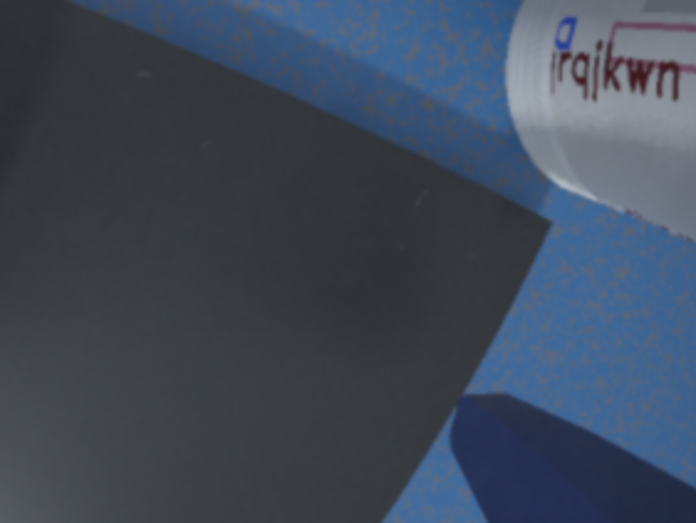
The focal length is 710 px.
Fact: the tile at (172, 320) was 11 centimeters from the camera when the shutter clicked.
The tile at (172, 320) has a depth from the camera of 11 centimeters.
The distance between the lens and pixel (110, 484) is 11.7 centimeters.
